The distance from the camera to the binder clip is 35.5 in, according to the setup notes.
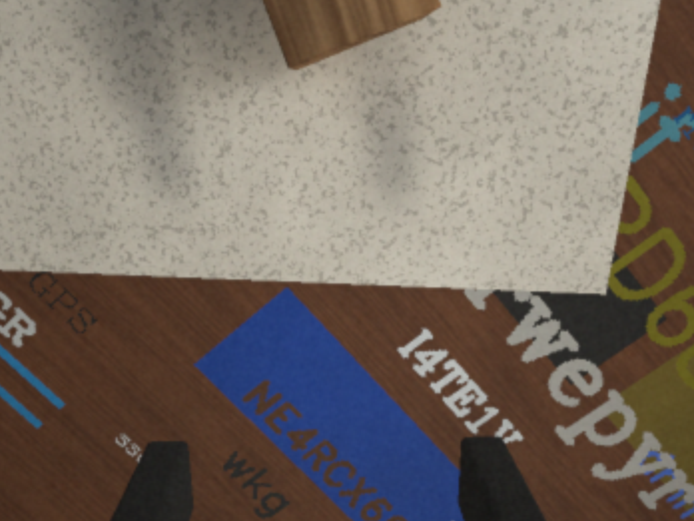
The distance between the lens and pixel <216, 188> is 8.5 in.
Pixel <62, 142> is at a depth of 8.3 in.
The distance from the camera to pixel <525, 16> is 7.9 in.
